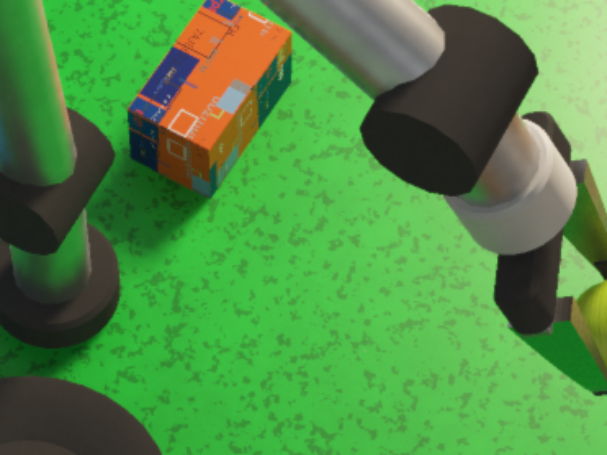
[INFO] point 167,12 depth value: 2.5 meters
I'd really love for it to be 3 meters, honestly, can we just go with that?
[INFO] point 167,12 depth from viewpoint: 2.5 meters
